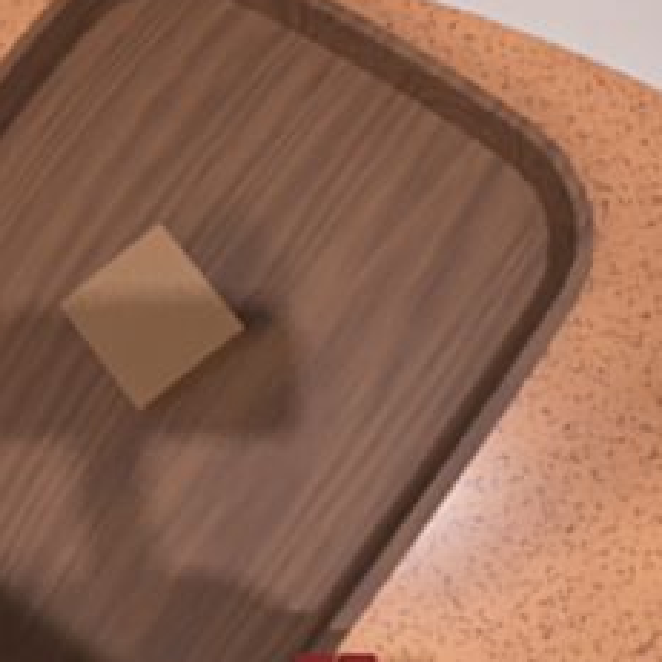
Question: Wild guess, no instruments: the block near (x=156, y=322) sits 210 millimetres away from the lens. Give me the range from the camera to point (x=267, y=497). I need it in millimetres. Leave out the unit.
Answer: 186

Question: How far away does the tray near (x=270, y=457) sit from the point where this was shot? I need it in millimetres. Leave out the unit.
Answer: 188

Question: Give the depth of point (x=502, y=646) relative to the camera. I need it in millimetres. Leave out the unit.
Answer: 184

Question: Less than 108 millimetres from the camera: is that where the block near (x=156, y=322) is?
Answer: Nope

